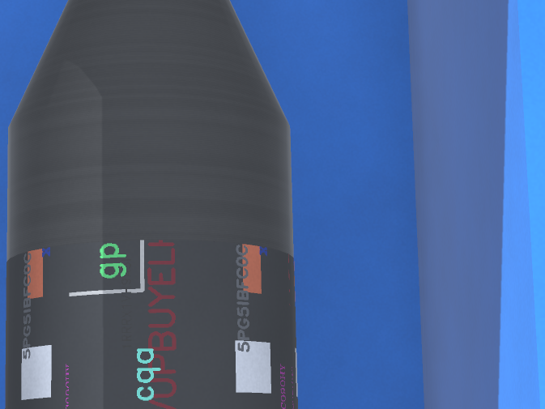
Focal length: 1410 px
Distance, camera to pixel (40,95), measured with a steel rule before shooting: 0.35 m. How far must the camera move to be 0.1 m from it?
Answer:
0.25 m
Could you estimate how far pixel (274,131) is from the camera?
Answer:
0.356 m
